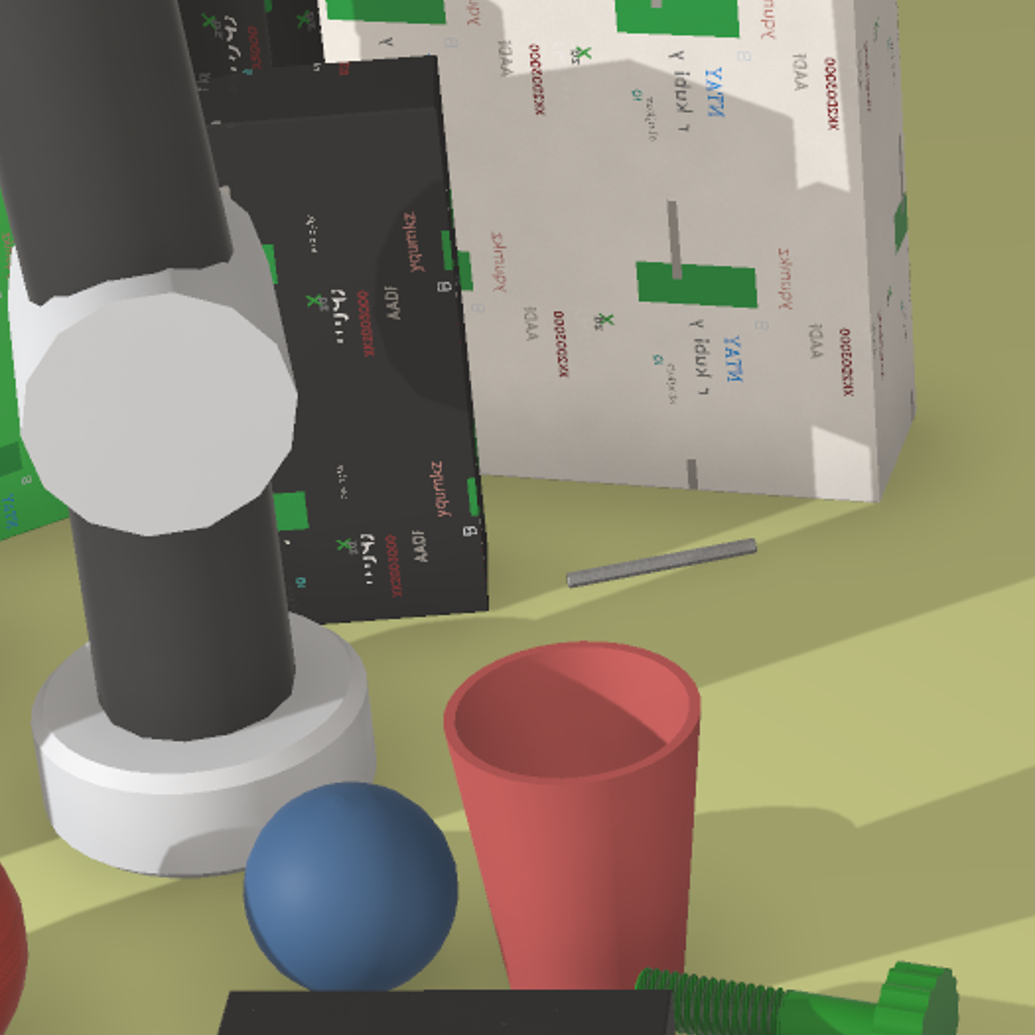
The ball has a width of 5.5 cm.
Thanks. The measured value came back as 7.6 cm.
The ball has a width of 7.6 cm.
